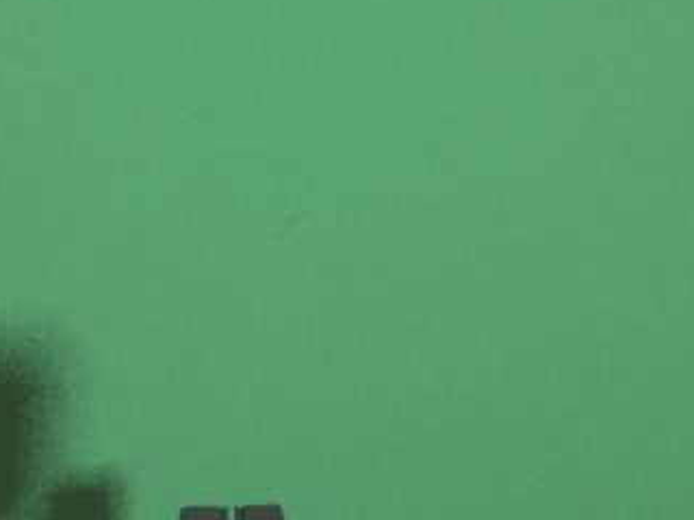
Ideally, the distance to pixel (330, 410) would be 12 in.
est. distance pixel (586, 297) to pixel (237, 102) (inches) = 4
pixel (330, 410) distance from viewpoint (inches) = 11
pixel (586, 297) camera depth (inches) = 11
